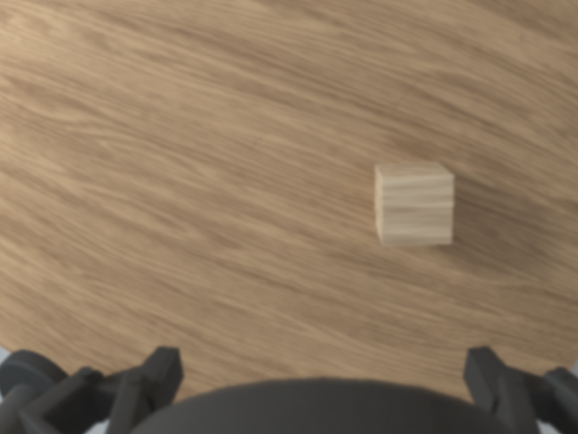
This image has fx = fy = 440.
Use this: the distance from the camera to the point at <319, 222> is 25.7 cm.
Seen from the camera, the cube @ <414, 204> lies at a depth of 21.1 cm.
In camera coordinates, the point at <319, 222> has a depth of 25.7 cm.
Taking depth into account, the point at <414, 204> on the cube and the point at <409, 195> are 0.5 cm apart.
